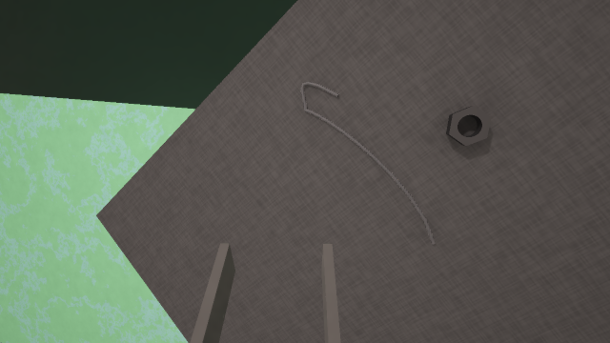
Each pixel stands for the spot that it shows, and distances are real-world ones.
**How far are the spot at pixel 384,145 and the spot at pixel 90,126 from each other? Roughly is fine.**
68 inches.

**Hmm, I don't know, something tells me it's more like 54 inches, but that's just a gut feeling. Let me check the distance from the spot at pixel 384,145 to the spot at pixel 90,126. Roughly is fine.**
68 inches.

